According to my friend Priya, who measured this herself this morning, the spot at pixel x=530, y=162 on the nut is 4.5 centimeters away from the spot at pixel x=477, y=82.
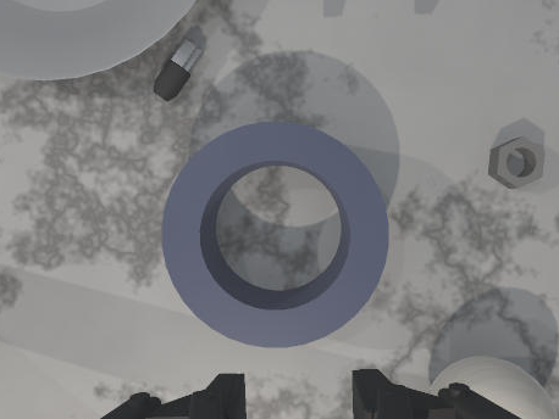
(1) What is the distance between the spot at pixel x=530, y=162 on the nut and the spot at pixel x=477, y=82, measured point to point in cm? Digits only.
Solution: 4.5
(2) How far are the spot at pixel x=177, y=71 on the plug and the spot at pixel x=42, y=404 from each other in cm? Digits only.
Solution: 17.7
